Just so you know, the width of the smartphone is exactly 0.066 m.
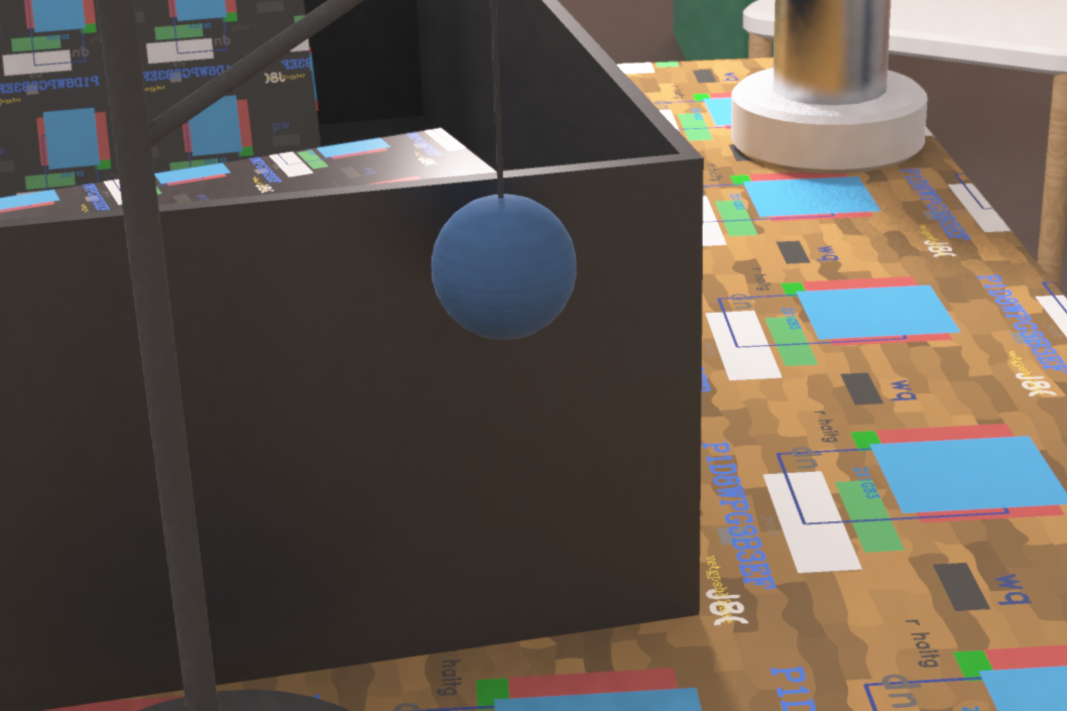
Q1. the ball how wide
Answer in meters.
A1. roughly 0.041 m

